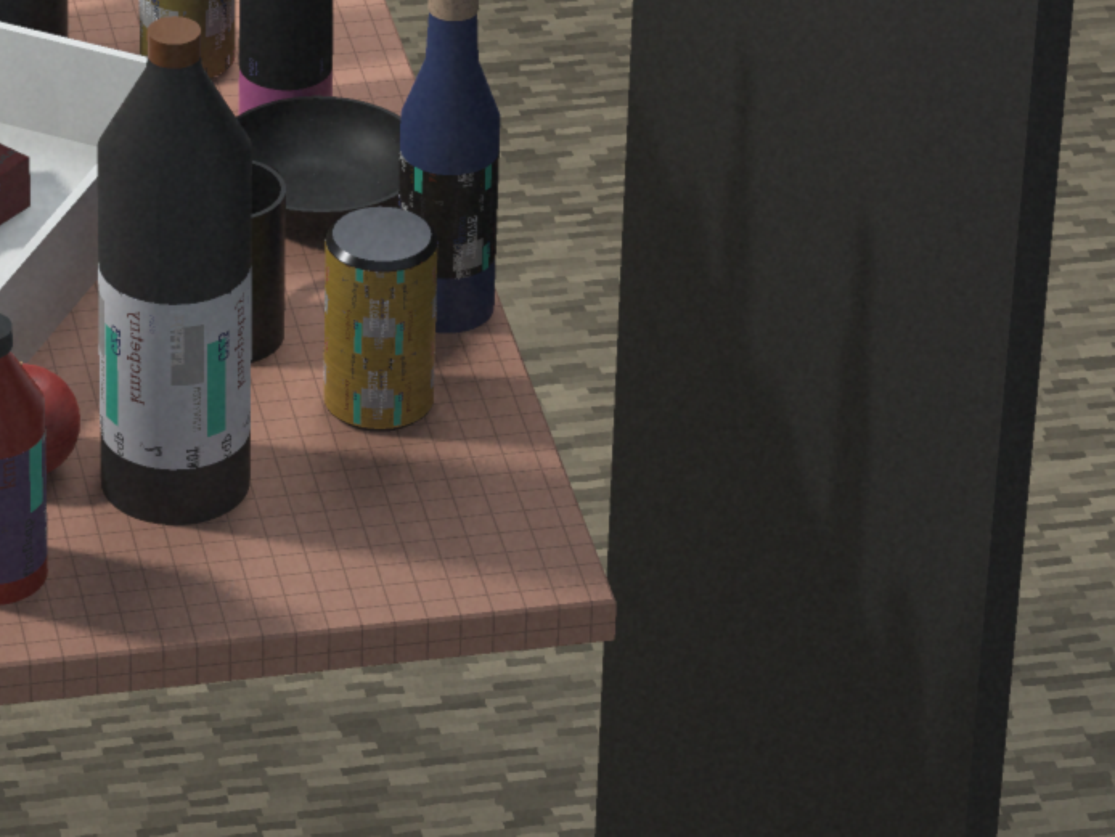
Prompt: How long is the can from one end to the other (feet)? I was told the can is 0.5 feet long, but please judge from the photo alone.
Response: 0.4 feet

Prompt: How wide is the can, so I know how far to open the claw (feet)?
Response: 0.2 feet

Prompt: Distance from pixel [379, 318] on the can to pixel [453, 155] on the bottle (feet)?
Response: 0.4 feet

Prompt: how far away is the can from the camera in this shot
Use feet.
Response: 11.4 feet

